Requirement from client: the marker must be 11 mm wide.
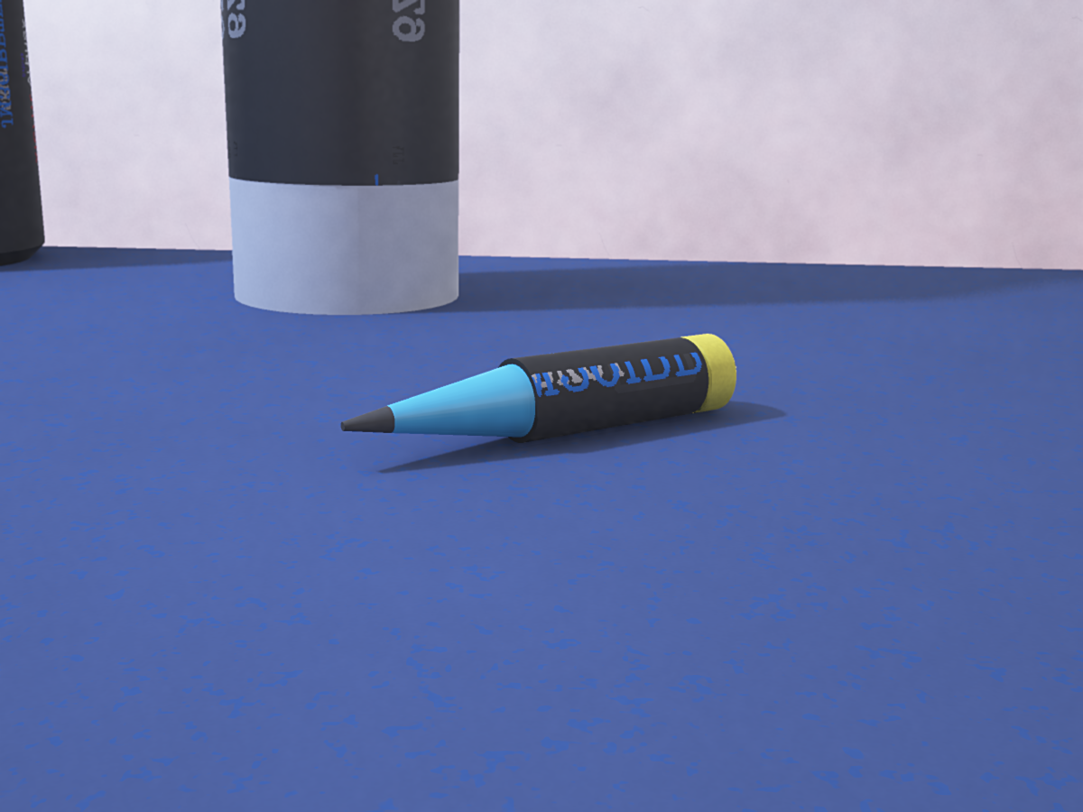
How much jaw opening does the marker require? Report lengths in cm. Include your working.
Depth ~ 22.7 cm
Opposite edges: (533, 355), (543, 438)
Span in the image = sqrt((543 - 533)**2 + (438 - 355)**2) = 84 px
Focal length ~ 1140 px
True span = depth * span in the image / focal length = 22.7 * 84 / 1140 = 1.7 cm
